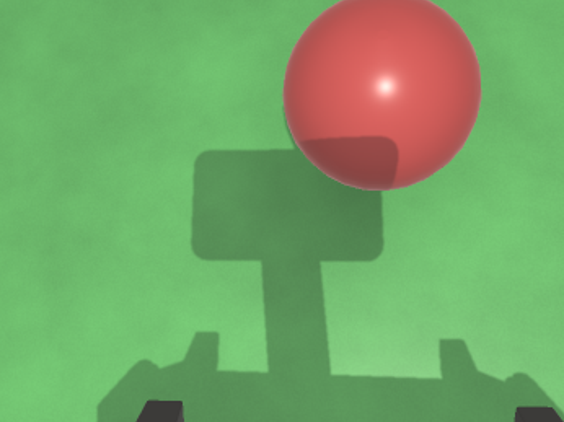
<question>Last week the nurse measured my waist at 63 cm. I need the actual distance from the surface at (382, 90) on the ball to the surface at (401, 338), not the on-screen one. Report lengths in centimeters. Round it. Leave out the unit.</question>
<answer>9</answer>
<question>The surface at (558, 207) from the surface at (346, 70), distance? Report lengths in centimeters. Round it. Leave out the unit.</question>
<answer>10</answer>
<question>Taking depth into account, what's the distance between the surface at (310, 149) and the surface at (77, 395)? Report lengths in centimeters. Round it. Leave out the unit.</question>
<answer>12</answer>
